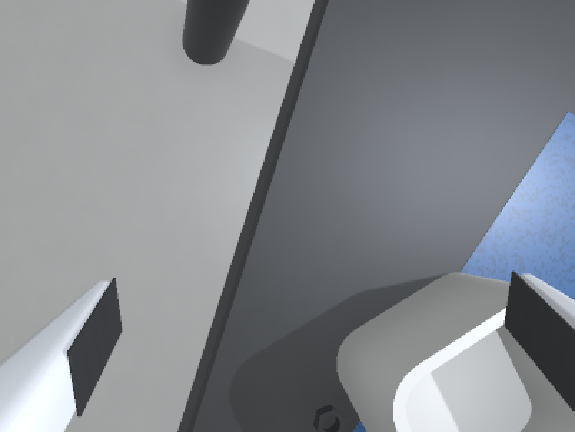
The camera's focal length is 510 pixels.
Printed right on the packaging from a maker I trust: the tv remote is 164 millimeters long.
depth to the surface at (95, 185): 917 millimeters
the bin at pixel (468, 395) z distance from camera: 266 millimeters
